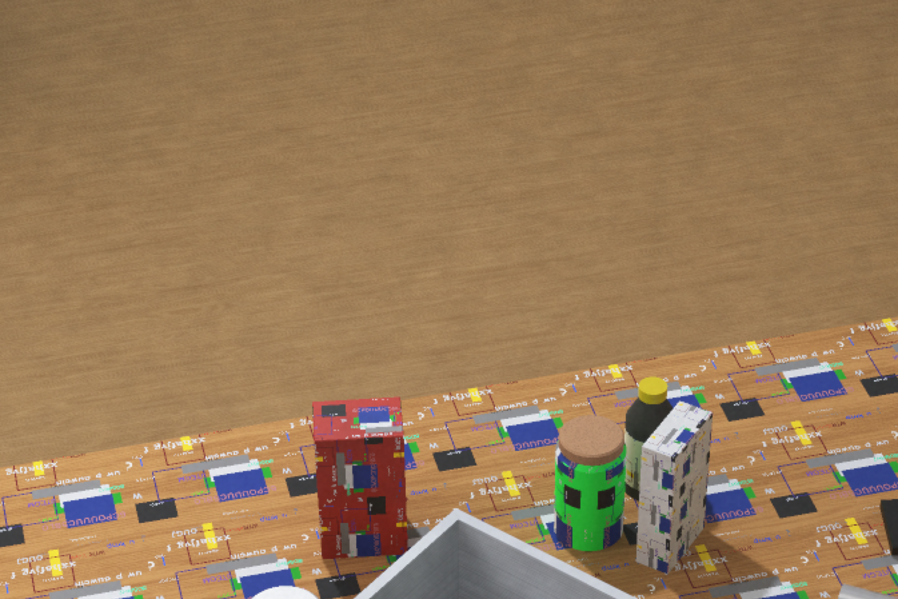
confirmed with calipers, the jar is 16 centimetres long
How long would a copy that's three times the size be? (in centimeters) It works out to 48cm.
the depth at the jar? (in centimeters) 270cm.
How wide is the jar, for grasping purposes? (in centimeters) 8cm
